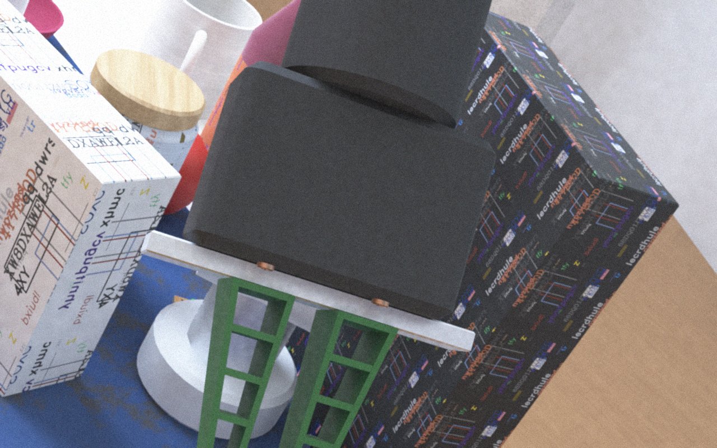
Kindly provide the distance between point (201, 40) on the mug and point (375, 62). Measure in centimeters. ~71.6 centimeters.
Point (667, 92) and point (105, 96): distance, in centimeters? ~393.1 centimeters.
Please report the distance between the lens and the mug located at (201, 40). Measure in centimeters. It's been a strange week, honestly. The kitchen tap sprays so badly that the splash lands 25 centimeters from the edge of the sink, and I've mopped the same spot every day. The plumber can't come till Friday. ~102.1 centimeters.
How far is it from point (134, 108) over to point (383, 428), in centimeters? ~24.2 centimeters.
